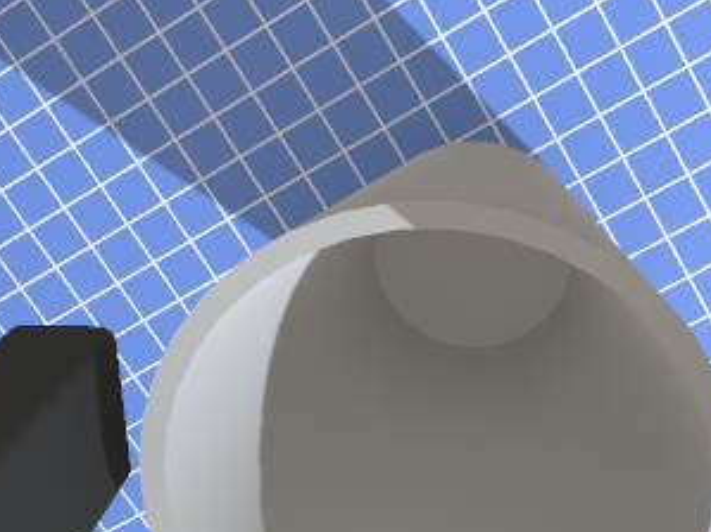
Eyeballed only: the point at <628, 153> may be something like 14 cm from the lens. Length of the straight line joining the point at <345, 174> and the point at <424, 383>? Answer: 4.8 cm
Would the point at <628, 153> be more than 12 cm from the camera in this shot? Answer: Yes
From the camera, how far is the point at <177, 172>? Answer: 20.5 cm
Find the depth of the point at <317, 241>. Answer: 9.9 cm
